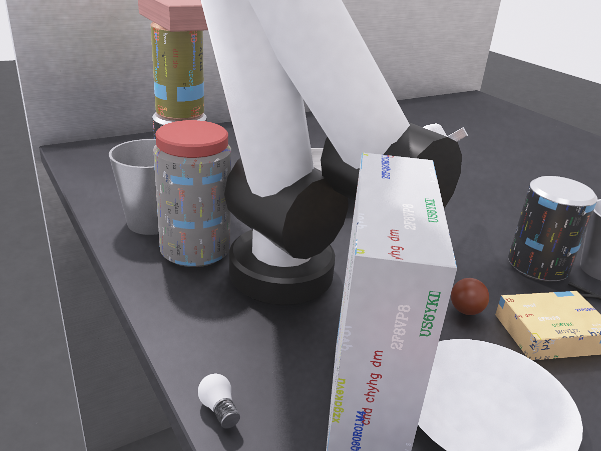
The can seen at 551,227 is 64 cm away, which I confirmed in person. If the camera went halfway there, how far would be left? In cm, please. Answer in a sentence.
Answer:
That would be 32 cm.
